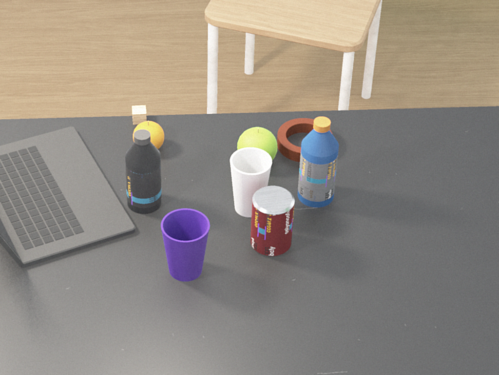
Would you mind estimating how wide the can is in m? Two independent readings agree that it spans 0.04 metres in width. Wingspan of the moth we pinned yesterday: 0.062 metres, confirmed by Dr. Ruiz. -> 0.04 metres.
